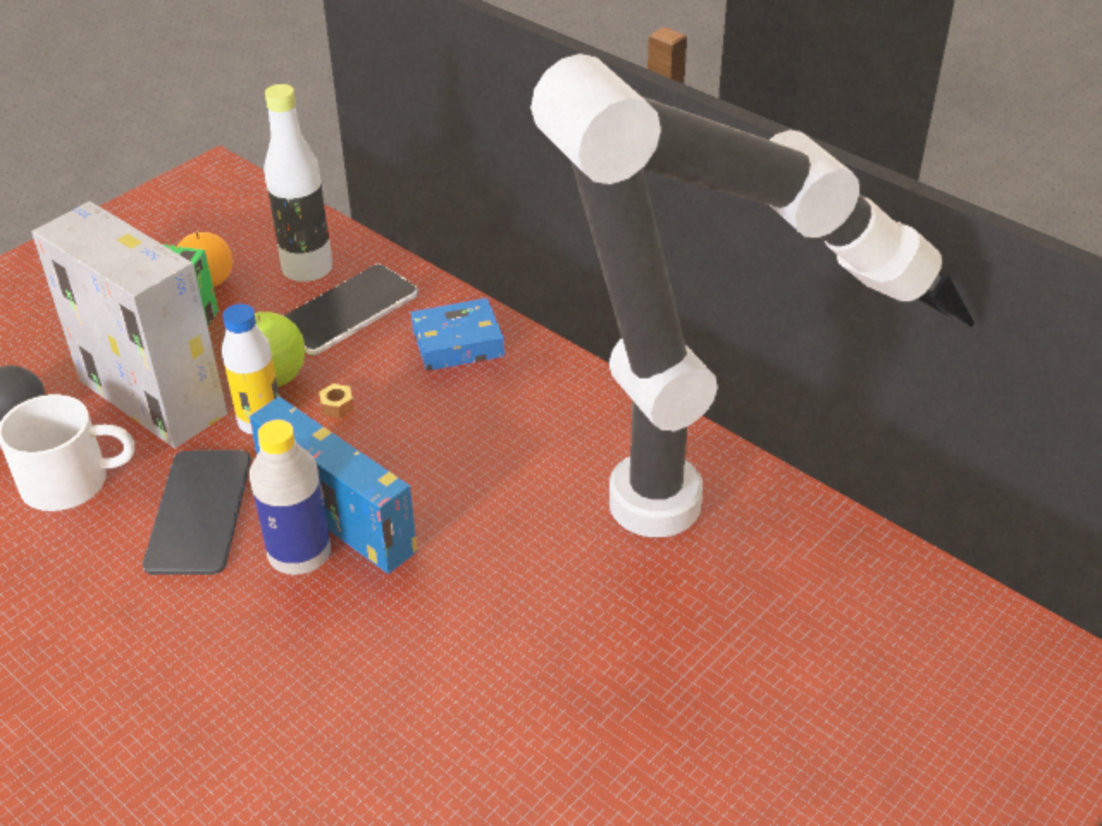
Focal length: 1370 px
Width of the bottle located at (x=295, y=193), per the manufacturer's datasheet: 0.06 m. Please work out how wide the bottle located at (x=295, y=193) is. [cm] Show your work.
Actual size ~ 6.0 cm (from the question)
No estimate is needed, so the answer is 6.0 cm.
